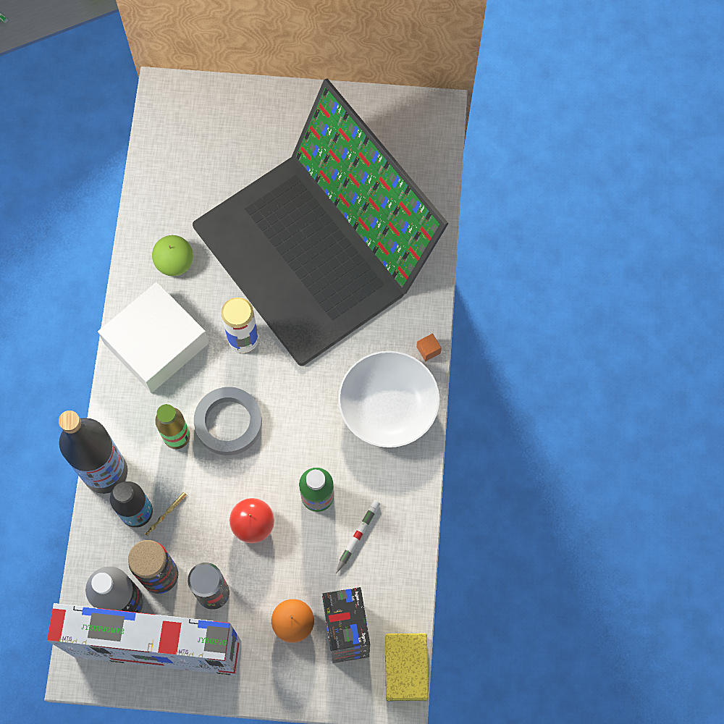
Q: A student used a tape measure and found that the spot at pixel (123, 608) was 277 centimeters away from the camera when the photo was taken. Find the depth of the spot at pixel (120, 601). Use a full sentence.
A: The camera sees the spot at pixel (120, 601) at a depth of 274 centimeters.
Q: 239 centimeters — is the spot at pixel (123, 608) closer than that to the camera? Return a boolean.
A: false
